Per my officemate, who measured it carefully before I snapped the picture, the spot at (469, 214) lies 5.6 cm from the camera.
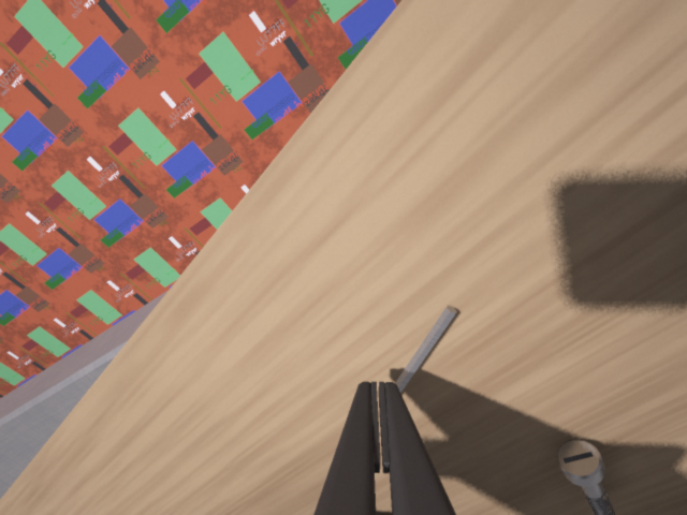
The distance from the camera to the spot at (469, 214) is 5.6 cm.
